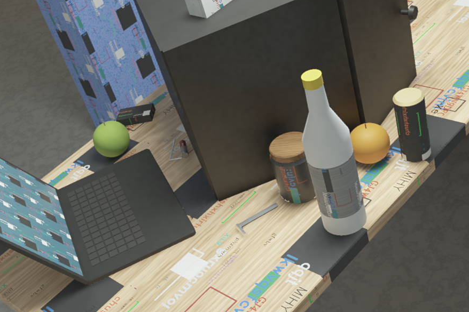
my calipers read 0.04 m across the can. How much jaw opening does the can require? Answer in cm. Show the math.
Physical span ≈ 4.0 cm (as stated)
There's nothing to calculate: the width is 4.0 cm.
